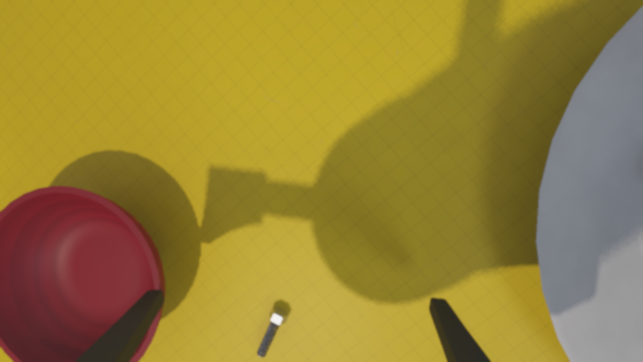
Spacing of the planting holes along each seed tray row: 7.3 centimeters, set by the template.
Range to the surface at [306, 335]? 17.8 centimeters
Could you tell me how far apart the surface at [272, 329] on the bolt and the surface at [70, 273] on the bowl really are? 11.1 centimeters
